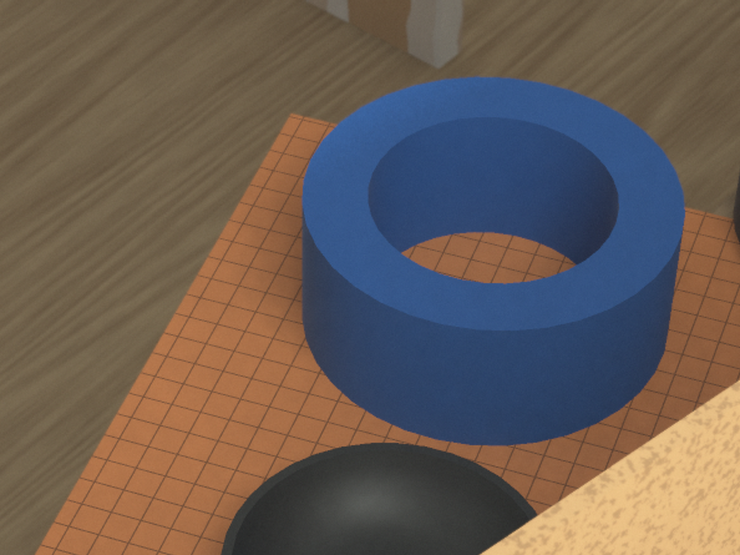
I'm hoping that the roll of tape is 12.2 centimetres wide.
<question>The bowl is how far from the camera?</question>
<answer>74.3 centimetres</answer>
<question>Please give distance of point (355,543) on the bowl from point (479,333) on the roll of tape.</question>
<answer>7 centimetres</answer>
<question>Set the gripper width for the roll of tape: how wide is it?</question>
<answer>11.2 centimetres</answer>
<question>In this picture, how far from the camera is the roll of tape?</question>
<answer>74.2 centimetres</answer>
